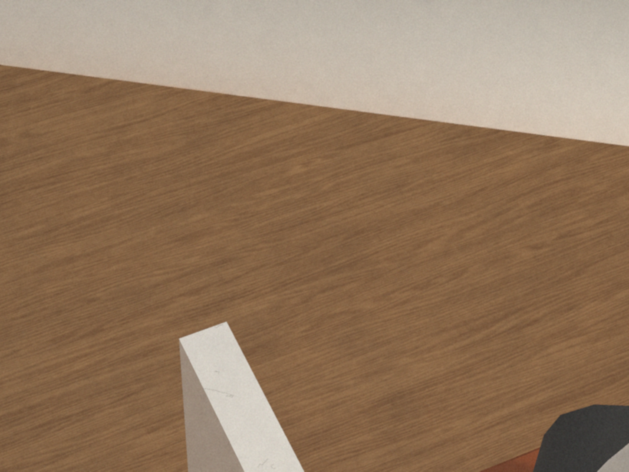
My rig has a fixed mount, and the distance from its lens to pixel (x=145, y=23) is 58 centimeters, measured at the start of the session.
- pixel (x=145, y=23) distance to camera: 58 centimeters
